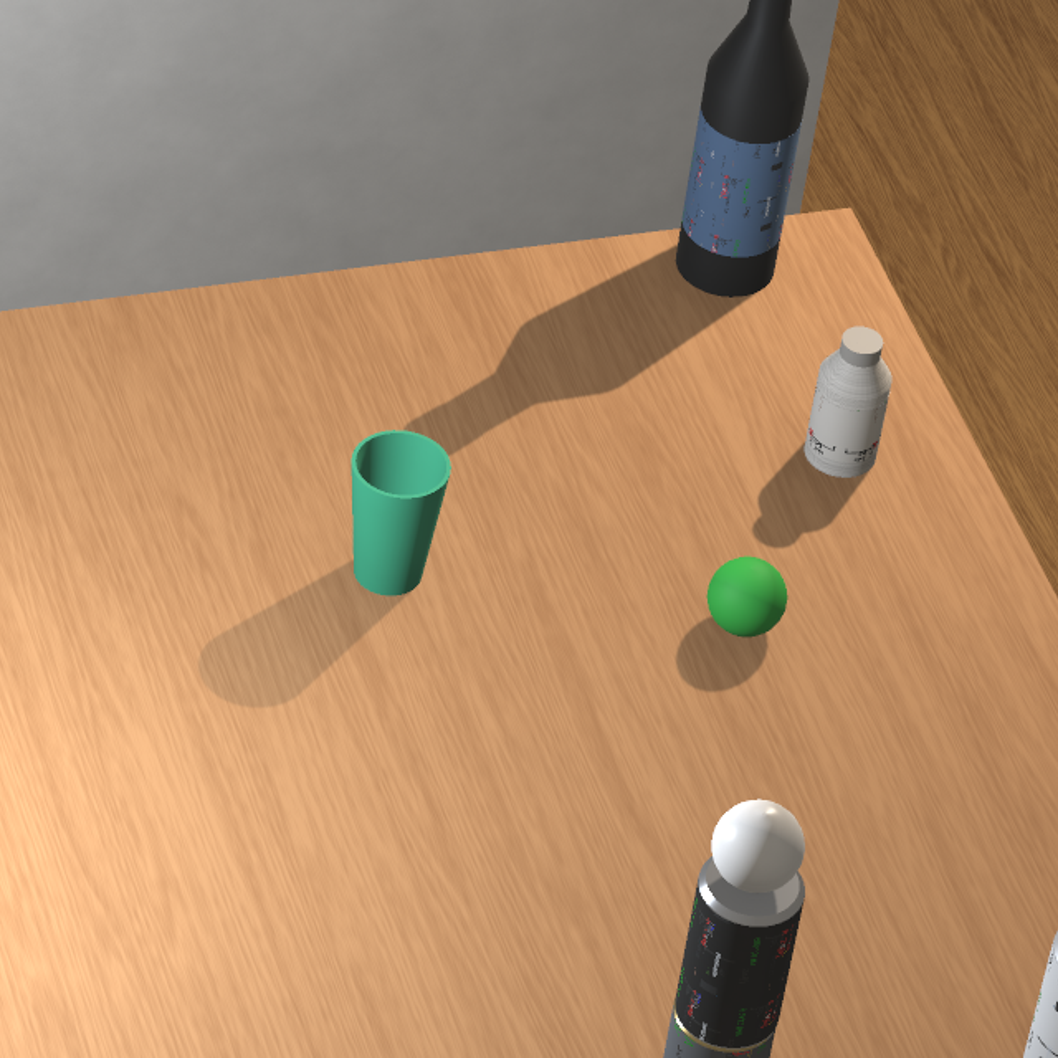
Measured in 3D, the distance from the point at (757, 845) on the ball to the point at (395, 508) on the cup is 0.57 metres.
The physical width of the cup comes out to 0.06 metres.
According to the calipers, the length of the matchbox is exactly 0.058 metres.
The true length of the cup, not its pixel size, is 0.12 metres.
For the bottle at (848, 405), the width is 0.05 metres.
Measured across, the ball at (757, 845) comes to 0.06 metres.
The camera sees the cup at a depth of 3.68 metres.
